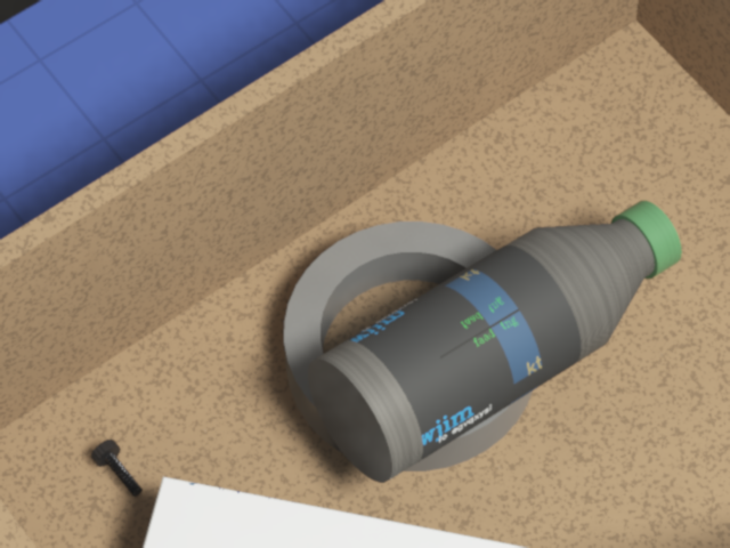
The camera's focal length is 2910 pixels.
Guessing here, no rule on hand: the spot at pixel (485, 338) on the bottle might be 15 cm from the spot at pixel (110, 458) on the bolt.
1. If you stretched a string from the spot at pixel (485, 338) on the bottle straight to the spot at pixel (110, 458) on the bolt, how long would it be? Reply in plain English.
17 cm
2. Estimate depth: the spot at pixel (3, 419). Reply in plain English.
The spot at pixel (3, 419) sits about 120.8 cm away.
